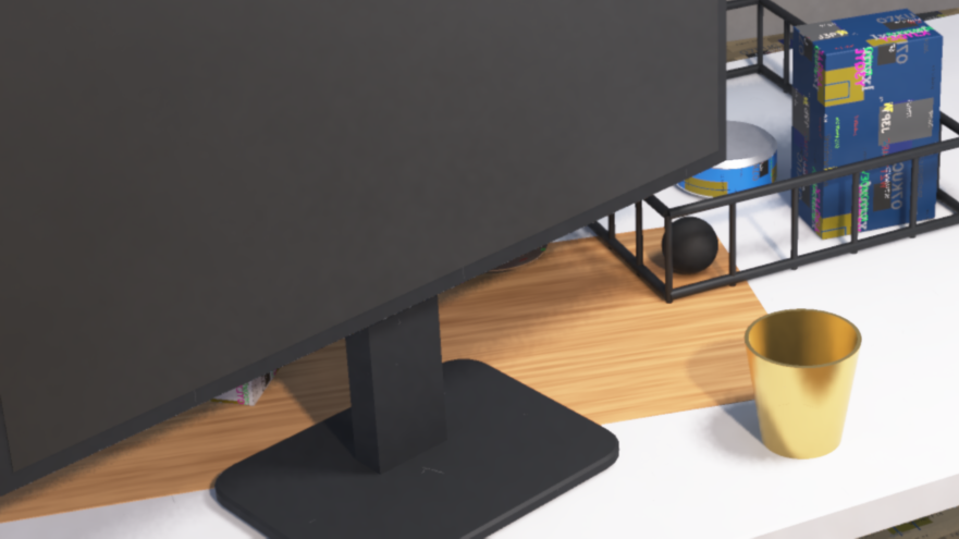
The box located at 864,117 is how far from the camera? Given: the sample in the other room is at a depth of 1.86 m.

Around 1.66 m.

